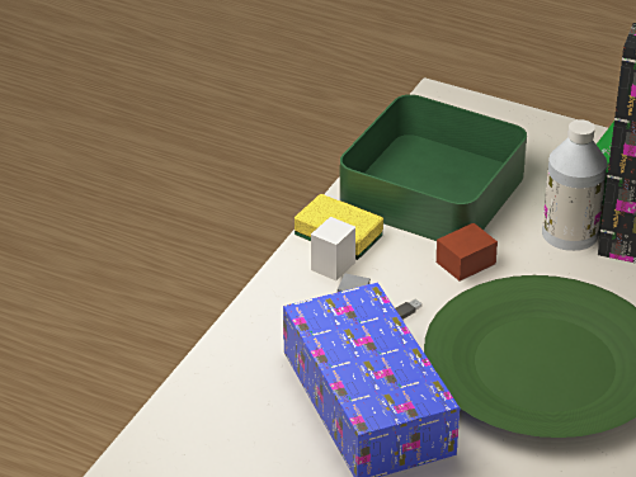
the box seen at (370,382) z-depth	1.81 m
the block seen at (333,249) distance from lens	2.02 m
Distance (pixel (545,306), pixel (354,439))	0.35 m
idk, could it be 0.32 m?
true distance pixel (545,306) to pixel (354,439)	0.35 m
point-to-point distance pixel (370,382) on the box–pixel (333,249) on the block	0.25 m
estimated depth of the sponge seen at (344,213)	2.1 m
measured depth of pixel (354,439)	1.76 m
